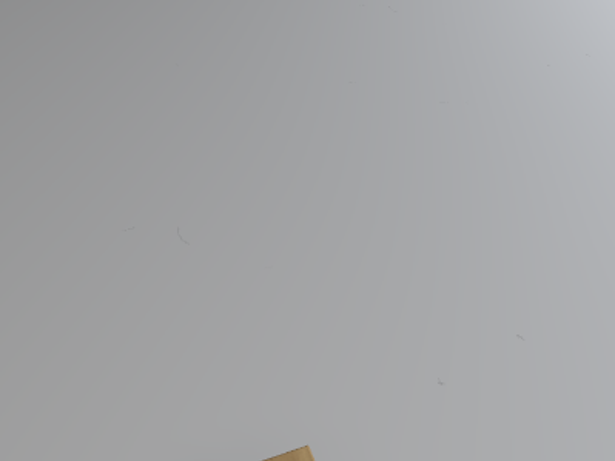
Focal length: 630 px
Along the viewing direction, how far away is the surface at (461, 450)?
Around 237 mm.

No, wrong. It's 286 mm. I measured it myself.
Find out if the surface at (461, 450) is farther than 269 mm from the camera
Yes.

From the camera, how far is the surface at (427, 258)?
Around 380 mm.

